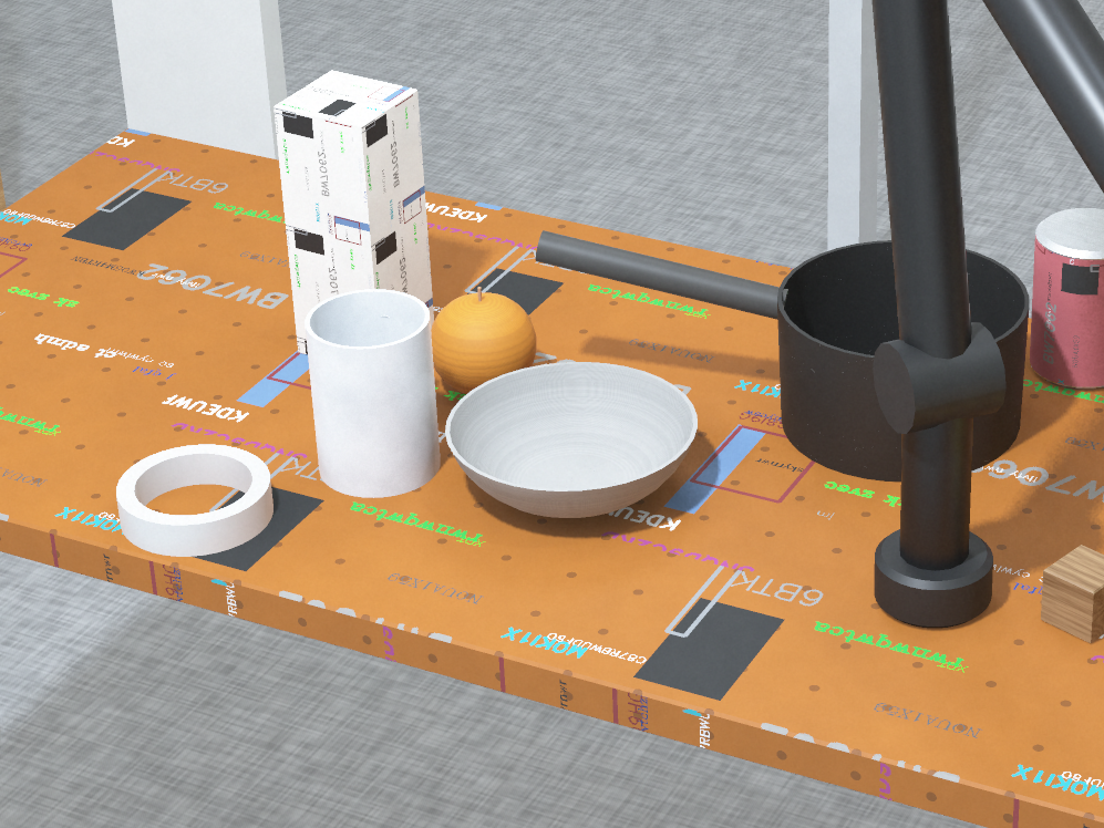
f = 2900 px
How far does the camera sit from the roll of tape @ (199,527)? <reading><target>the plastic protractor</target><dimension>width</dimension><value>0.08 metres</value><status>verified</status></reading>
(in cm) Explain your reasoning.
Physical span ≈ 9.7 cm
Edges: (118, 508), (272, 492)
Span in pixels = √((272 − 118)² + (508 − 492)²) = 155 px
Distance from the camera = focal length × physical span / span in pixels = 2900 × 9.7 / 155 = 181.5 cm
